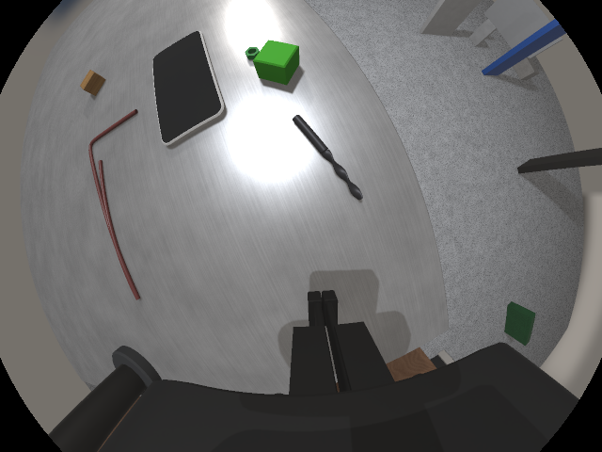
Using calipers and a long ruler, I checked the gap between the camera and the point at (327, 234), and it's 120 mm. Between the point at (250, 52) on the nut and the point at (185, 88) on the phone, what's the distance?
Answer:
roughly 54 mm
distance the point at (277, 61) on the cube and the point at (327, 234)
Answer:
roughly 108 mm
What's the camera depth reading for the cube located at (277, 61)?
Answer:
roughly 91 mm
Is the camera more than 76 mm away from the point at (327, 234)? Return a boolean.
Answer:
true
